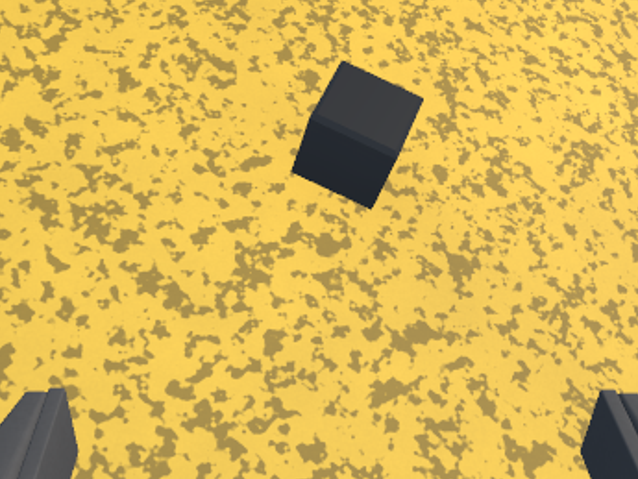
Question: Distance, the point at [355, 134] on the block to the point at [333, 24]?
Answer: Approx. 6.7cm.

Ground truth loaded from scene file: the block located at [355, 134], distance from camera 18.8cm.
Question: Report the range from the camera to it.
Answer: 18.8cm.

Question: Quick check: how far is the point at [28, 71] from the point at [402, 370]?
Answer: Approx. 12cm.

